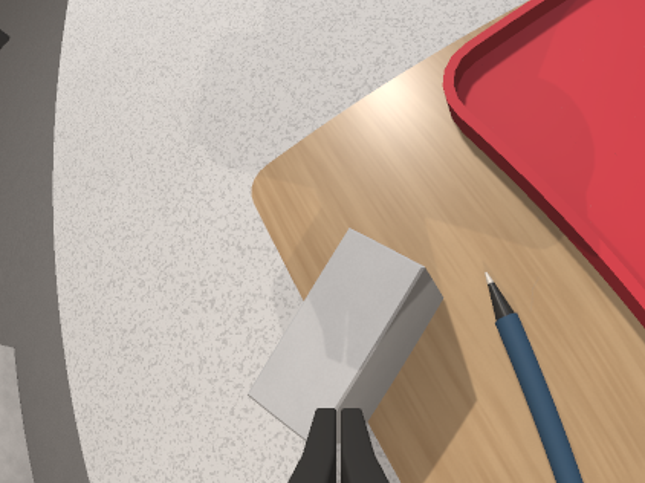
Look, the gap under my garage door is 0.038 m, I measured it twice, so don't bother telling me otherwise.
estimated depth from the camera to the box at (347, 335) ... 0.136 m
